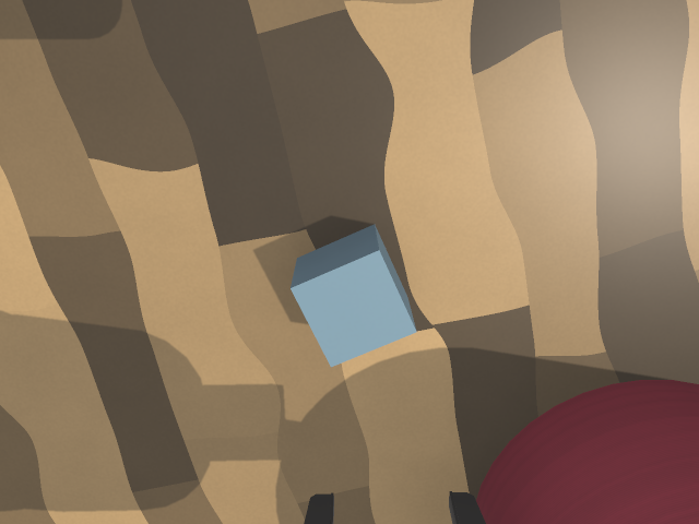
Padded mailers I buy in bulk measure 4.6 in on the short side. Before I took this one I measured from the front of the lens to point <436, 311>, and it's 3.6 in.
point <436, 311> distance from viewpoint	3.6 in.
